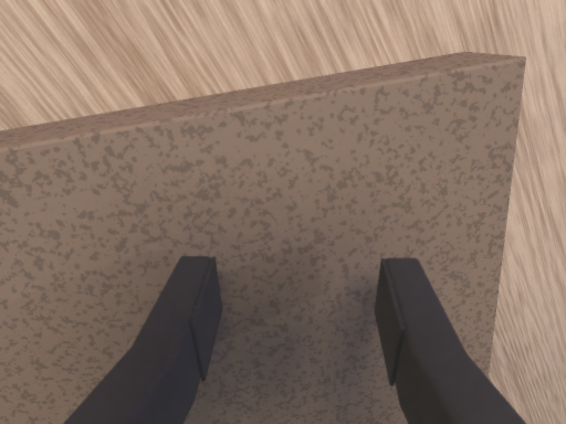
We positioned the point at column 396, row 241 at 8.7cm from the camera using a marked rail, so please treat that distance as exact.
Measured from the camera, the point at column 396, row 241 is 8.7cm away.
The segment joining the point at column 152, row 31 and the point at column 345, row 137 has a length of 4.6cm.
